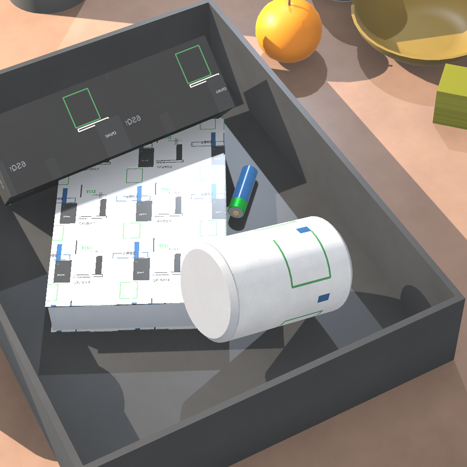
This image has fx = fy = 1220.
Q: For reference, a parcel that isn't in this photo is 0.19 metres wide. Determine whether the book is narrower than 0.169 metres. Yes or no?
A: yes
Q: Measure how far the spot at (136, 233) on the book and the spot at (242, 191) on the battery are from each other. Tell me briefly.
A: Approximately 0.107 metres.
